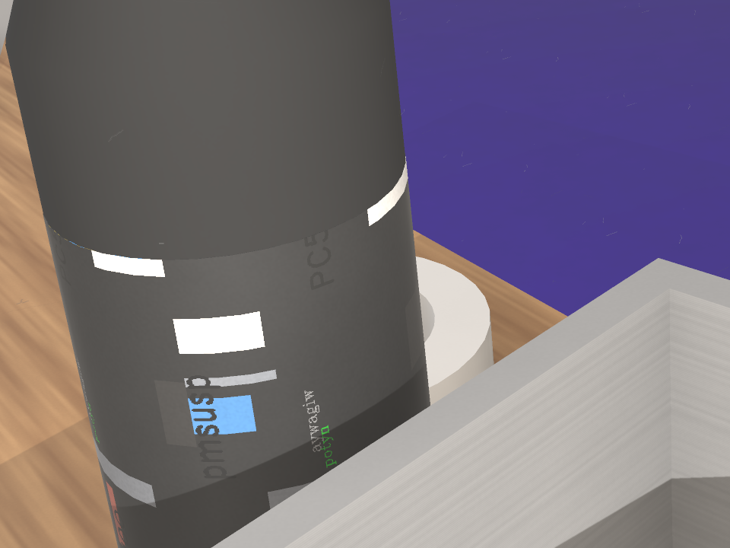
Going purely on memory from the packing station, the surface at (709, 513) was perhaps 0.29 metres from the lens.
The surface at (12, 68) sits 0.29 metres from the camera.
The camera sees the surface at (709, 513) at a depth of 0.33 metres.
